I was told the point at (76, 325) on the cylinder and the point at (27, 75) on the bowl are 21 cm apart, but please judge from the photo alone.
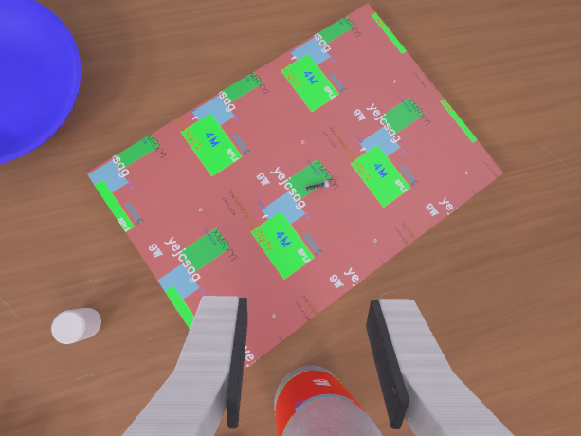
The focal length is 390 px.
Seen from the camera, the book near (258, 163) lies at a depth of 27 cm.
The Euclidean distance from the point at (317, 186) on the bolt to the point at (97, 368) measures 19 cm.
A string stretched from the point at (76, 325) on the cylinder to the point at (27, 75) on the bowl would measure 18 cm.
